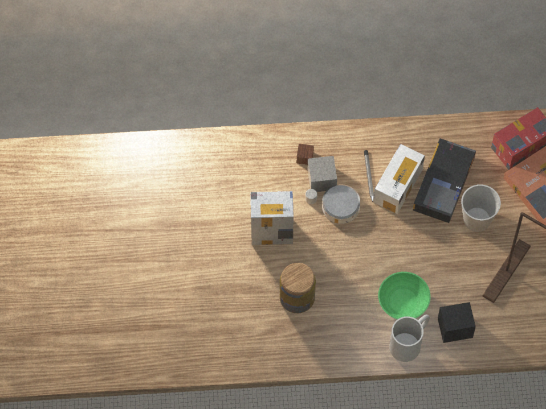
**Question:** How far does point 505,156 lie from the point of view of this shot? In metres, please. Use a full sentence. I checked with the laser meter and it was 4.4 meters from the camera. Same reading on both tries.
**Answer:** The range from the camera to point 505,156 is 4.4 meters.

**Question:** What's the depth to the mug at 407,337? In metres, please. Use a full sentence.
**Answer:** The distance between the lens and the mug at 407,337 is 4.27 meters.

